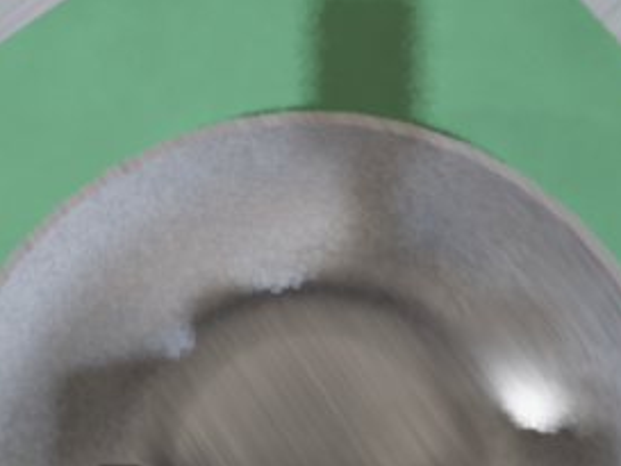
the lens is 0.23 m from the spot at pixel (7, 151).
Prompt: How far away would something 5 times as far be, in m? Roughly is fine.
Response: 1.15

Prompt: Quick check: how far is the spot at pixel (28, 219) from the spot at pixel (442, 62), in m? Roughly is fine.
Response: 0.13

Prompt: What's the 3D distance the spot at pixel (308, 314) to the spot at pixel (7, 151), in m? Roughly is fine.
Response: 0.1

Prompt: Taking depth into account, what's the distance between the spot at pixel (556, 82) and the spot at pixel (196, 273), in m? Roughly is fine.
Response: 0.12

